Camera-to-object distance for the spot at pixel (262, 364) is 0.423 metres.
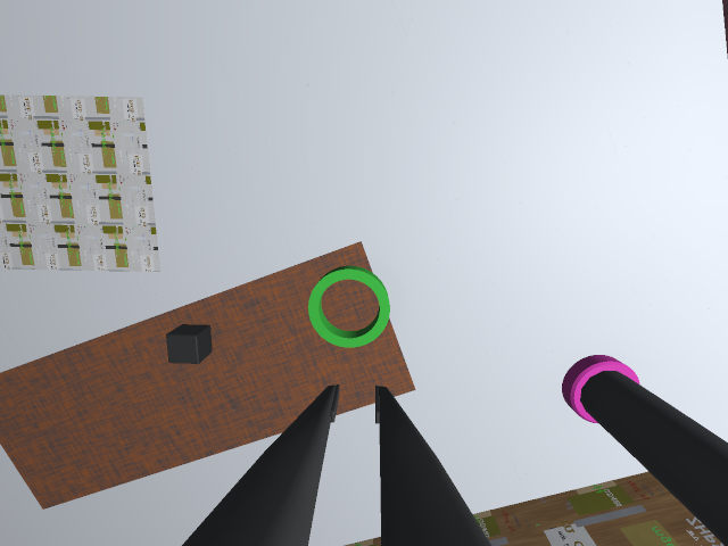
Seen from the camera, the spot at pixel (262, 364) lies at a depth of 0.423 metres.
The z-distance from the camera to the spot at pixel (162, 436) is 0.446 metres.
